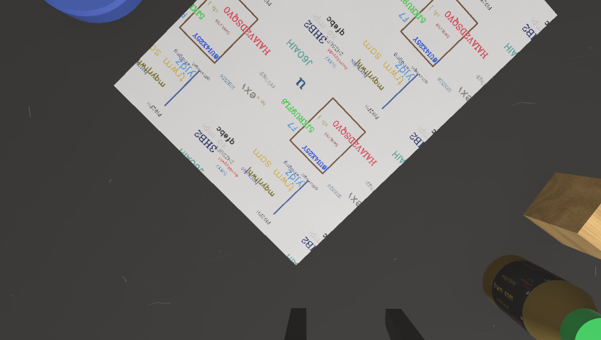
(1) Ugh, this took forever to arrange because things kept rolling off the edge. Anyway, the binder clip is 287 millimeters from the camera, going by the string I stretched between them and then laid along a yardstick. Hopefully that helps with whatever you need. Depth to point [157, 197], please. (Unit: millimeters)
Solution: 313
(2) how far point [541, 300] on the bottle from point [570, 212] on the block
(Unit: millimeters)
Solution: 70
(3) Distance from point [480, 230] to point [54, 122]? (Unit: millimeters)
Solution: 365
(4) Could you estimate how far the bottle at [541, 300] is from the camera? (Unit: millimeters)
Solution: 257
